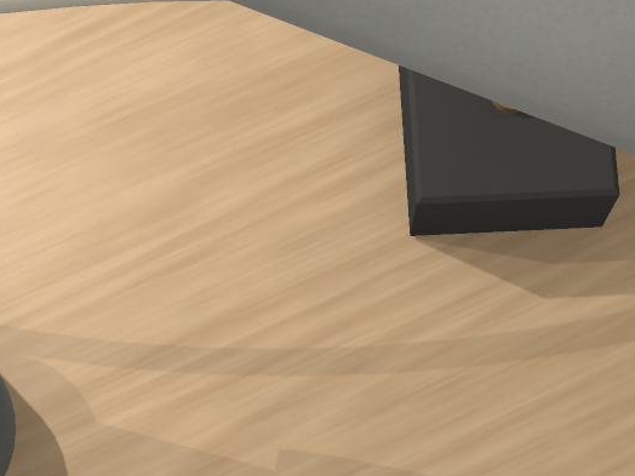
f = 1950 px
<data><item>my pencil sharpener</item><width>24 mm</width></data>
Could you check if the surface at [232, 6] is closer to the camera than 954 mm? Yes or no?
yes
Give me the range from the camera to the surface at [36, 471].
750 mm
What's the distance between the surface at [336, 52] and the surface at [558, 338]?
148 mm
